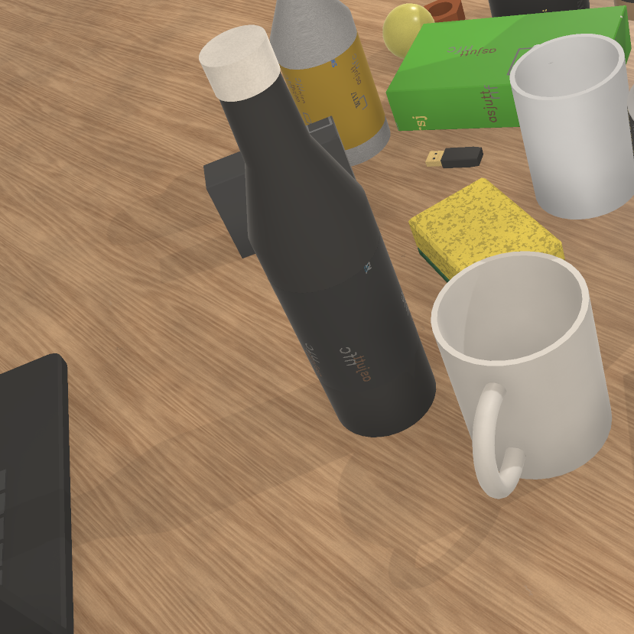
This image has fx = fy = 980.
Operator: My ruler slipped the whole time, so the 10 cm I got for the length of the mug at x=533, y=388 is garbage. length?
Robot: Estimated 11.3 cm.
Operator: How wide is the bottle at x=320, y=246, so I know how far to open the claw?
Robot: Close to 5.7 cm.
